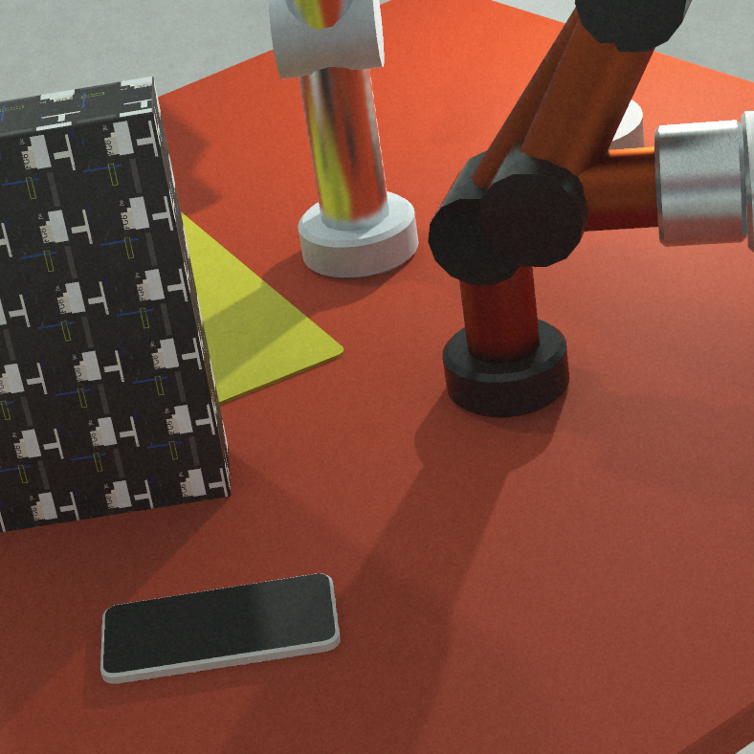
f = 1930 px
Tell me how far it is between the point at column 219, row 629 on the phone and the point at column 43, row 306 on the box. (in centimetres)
23
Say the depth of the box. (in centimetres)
121.1
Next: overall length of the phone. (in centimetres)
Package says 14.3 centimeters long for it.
14.3
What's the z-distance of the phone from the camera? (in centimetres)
116.2
